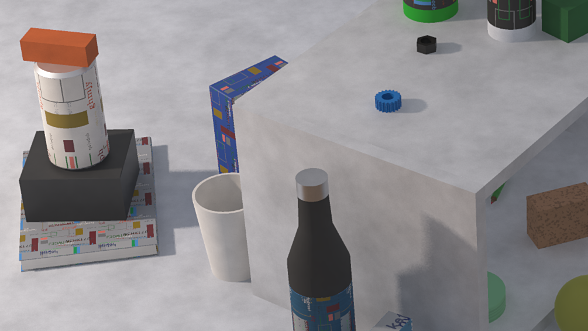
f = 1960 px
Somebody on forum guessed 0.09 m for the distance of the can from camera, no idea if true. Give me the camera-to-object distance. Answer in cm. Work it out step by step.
Actual span ≈ 6.5 cm
Edge pixels: (42, 118), (103, 109)
Span in pixels = √((103 − 42)² + (118 − 109)²) = 62 px
Distance = focal length × actual span / span in pixels = 1960 × 6.5 / 62 = 205.5 cm
